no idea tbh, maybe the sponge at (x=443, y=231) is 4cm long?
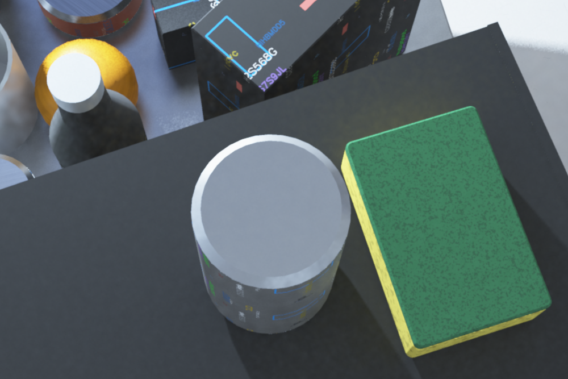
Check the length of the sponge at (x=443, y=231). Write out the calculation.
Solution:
Depth: about 56.1 cm
Endpoints: (408, 124), (481, 335)
Apparent size = sqrt((481 - 408)^2 + (335 - 124)^2) = 223 px
Focal length: about 1140 px
True size = depth * apparent size / focal length = 56.1 * 223 / 1140 = 11.0 cm
